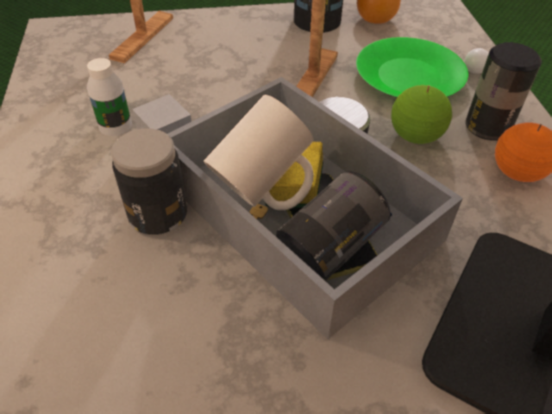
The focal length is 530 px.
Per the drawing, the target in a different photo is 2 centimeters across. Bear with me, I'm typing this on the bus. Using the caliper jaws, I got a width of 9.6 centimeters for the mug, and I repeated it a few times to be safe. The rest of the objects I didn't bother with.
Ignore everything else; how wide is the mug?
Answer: 9.6 centimeters
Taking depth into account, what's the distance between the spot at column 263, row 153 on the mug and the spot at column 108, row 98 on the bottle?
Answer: 23.8 centimeters
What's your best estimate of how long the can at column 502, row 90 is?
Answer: 11.6 centimeters
